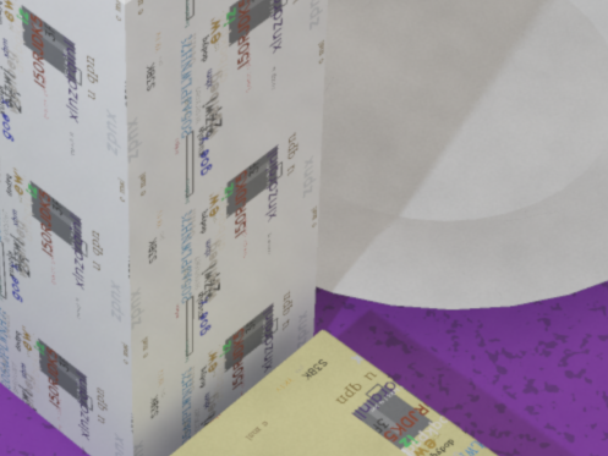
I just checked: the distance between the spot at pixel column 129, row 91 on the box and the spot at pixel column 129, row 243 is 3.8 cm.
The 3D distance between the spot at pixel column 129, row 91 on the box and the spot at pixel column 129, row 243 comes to 3.8 cm.
